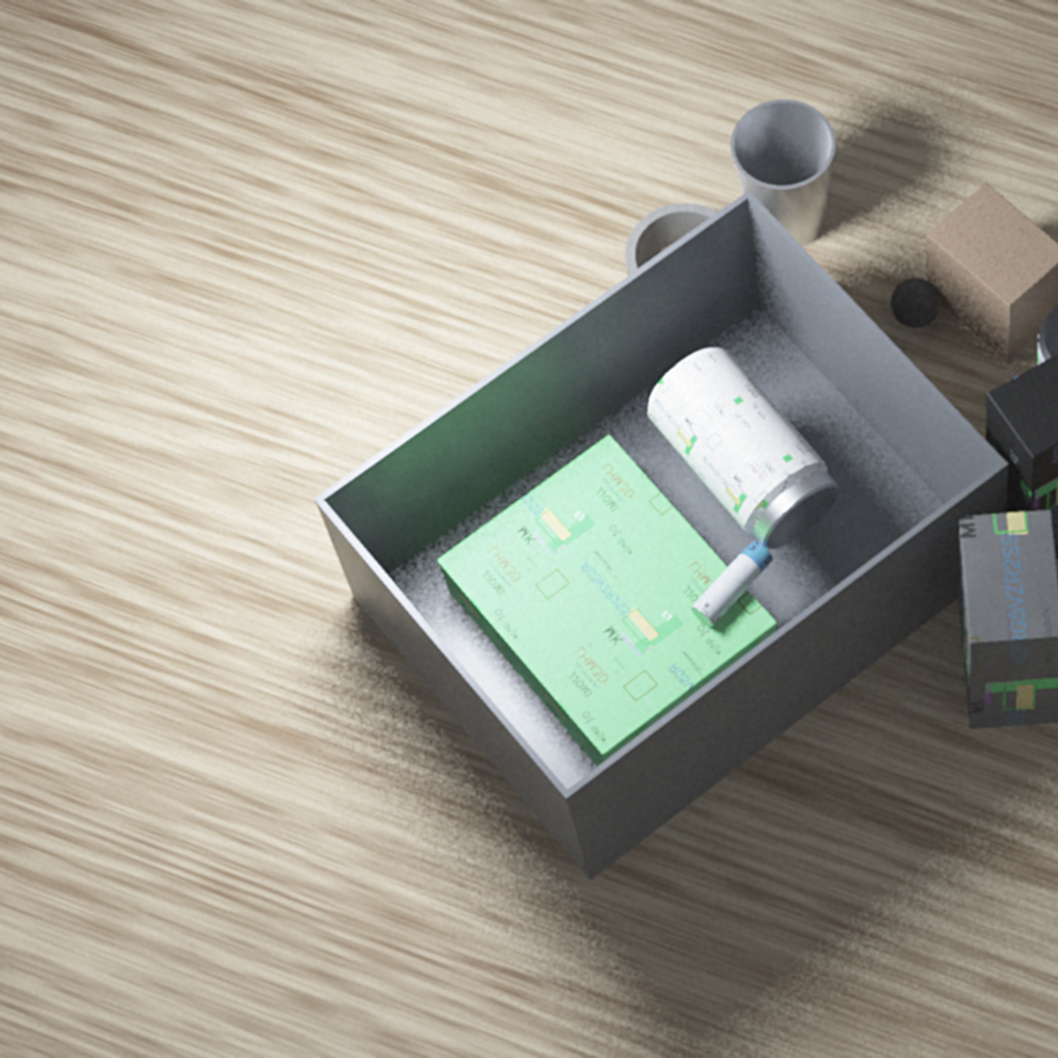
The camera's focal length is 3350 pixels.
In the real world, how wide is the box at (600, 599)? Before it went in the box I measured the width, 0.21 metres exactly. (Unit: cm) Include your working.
True span = 21.0 cm (from the question)
Answer: 21.0 cm
